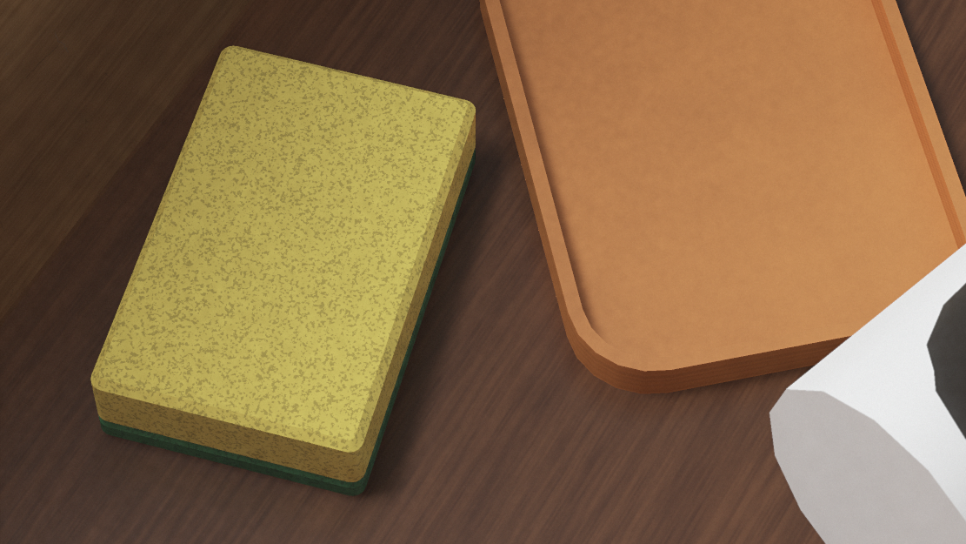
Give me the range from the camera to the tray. 75.8 cm.
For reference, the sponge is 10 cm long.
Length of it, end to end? 10 cm.
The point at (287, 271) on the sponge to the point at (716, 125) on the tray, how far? 11.8 cm.
